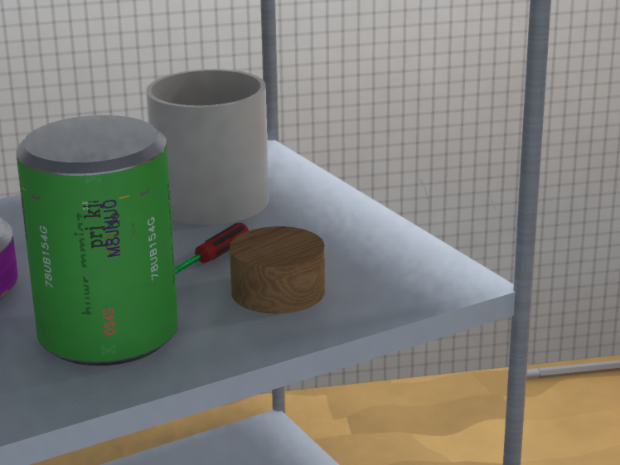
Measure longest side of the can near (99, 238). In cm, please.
12.6
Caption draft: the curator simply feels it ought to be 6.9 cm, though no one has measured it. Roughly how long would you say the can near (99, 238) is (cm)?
12.6
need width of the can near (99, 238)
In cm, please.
7.2
